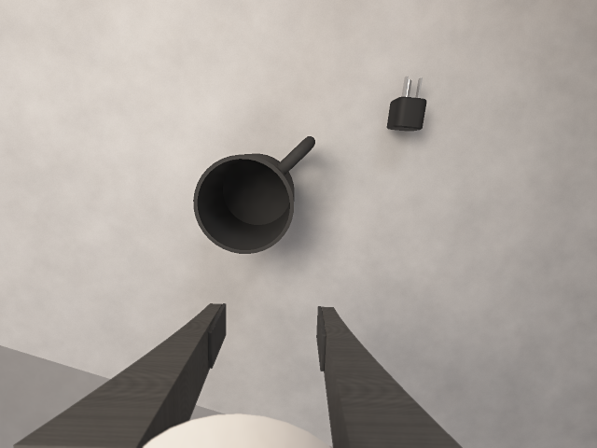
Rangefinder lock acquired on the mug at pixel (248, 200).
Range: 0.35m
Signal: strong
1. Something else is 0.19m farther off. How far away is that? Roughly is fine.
0.54m
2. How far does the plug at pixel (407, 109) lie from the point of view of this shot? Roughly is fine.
0.3m
